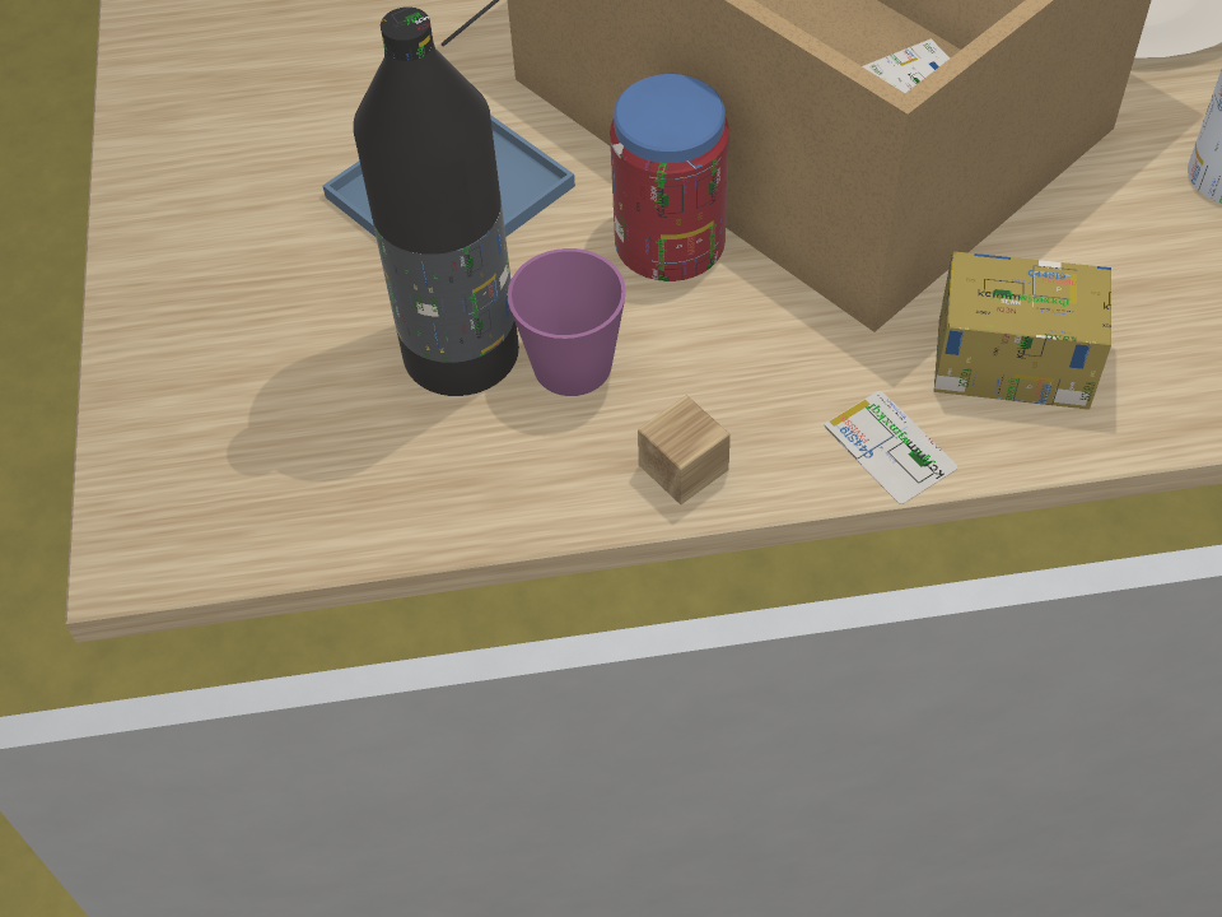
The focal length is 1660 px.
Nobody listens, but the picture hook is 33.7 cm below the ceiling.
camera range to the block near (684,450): 113.1 cm.
